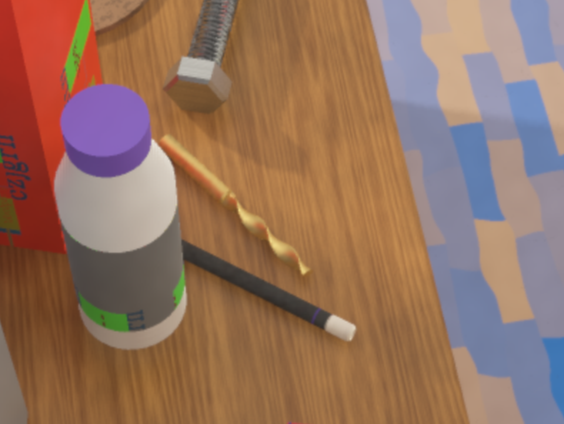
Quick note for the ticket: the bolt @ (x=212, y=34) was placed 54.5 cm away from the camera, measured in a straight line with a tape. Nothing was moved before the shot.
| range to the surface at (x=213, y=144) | 54 cm |
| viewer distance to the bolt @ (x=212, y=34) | 54.5 cm |
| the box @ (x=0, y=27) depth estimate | 41.7 cm |
